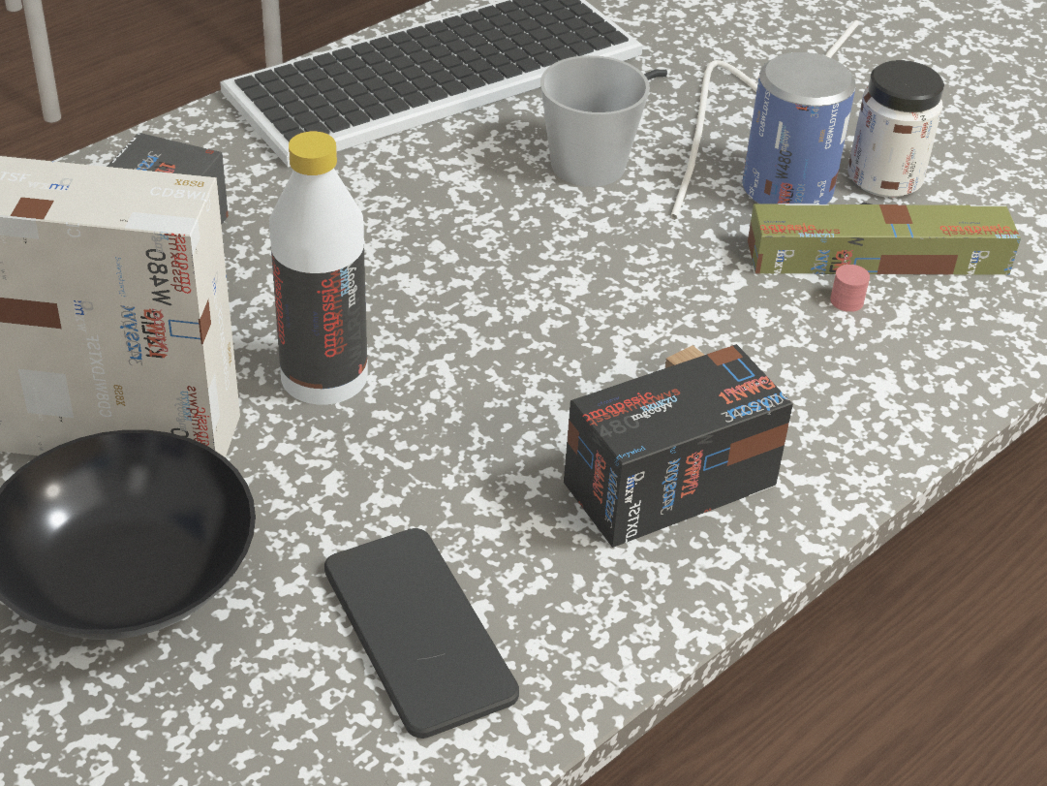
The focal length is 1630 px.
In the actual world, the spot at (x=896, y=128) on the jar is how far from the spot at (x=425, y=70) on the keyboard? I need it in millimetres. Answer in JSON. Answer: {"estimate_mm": 408}
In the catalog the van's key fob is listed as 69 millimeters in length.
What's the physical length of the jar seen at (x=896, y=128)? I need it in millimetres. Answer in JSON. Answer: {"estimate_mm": 108}
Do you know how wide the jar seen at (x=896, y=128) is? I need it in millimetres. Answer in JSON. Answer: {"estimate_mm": 60}
